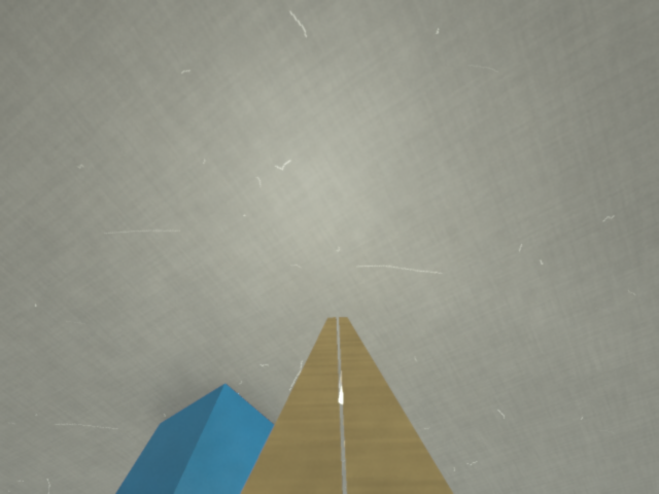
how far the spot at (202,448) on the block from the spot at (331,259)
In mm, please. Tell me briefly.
Around 83 millimetres.
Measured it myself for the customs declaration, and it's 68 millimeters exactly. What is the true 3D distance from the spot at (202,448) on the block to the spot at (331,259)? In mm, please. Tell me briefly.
68 millimetres, going by the figure you gave.
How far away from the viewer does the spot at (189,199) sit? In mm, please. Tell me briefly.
73 millimetres.
